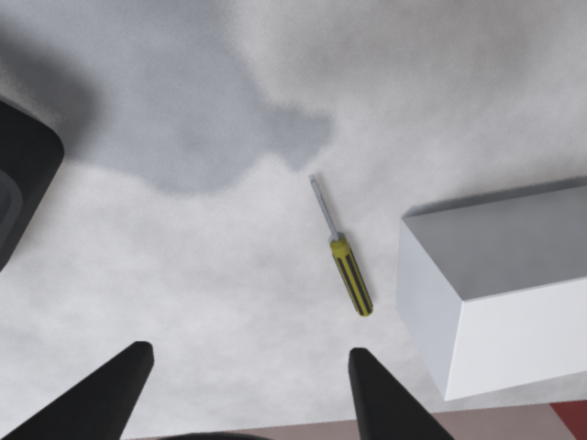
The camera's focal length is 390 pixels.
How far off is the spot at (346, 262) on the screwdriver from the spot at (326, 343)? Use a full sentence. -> The segment joining the spot at (346, 262) on the screwdriver and the spot at (326, 343) has a length of 8.5 cm.
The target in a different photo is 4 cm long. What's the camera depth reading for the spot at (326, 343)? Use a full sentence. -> The depth at the spot at (326, 343) is 29.3 cm.
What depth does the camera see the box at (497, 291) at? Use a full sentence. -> The distance between the lens and the box at (497, 291) is 18.3 cm.
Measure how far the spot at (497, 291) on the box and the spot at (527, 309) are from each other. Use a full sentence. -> A string stretched from the spot at (497, 291) on the box to the spot at (527, 309) would measure 2.2 cm.
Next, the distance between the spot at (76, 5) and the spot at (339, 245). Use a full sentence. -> The vector from the spot at (76, 5) to the spot at (339, 245) has a length of 17.1 cm.
